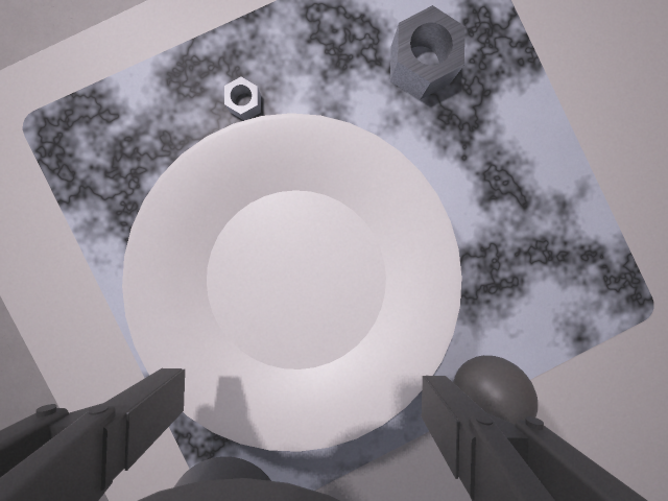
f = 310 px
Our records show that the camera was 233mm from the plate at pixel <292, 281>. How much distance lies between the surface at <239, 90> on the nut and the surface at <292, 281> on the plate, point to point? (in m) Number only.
0.149
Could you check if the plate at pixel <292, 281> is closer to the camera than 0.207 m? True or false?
false
